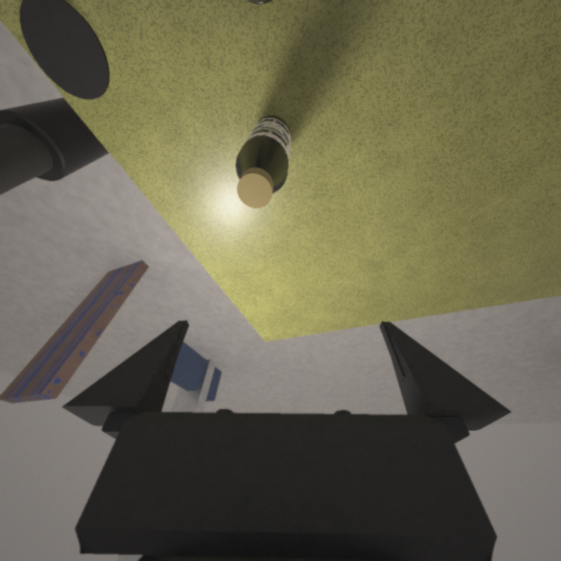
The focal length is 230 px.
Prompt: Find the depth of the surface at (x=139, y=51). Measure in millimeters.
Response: 260 millimeters

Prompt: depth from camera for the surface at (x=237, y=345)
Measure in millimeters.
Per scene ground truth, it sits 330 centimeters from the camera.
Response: 3300 millimeters

